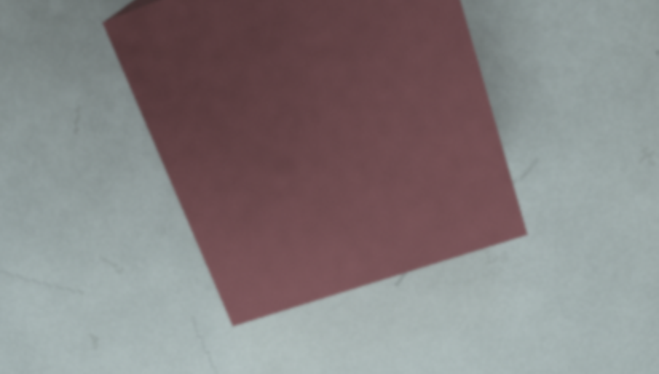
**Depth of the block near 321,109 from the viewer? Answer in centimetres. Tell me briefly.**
The camera is separated from the block near 321,109 by 12.5 centimeters.

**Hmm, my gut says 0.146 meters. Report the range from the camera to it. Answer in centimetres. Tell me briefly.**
The z-distance from the camera to the block near 321,109 is 12.5 centimeters.

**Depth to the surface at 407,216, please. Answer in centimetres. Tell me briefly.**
Relative to the camera, the surface at 407,216 sits at a depth of 13.1 centimeters.

